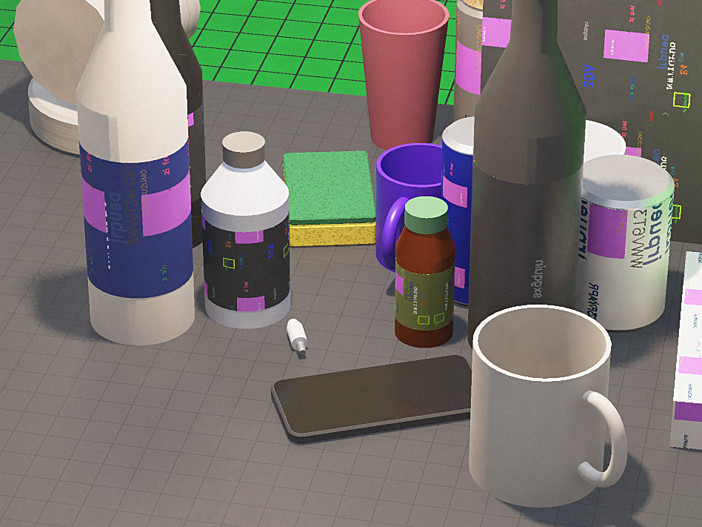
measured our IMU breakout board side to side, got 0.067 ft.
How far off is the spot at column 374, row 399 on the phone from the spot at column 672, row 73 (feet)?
1.1 ft

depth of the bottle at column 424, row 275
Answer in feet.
5.8 ft

